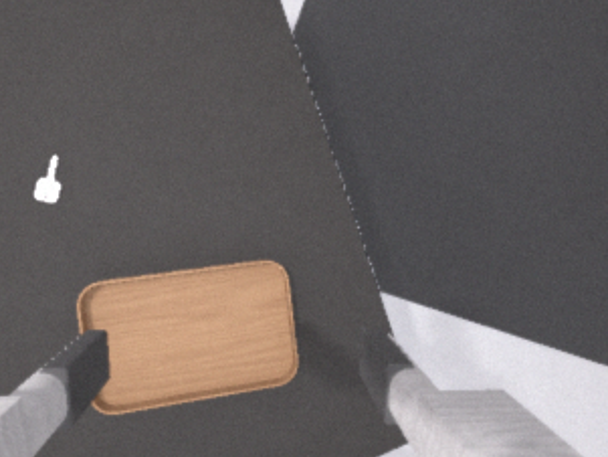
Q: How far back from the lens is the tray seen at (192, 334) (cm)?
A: 42.9 centimetres
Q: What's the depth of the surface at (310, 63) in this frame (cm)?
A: 117.6 centimetres
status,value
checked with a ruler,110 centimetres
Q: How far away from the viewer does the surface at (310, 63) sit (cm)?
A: 110 centimetres
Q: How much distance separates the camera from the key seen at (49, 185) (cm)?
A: 37.2 centimetres
